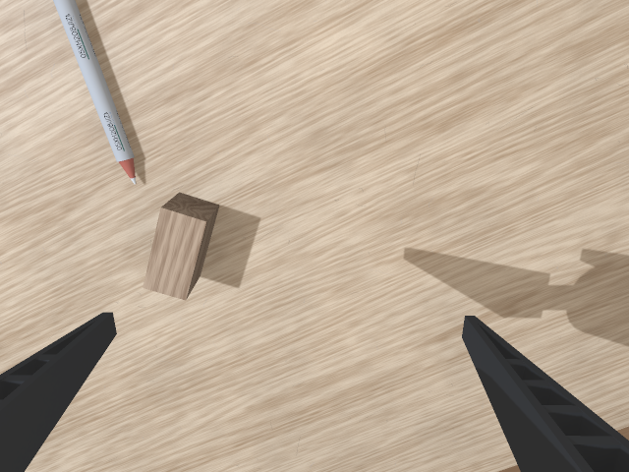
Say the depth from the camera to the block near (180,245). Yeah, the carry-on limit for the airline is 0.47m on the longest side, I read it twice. 0.249m
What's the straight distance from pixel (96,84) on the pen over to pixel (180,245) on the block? 0.101m
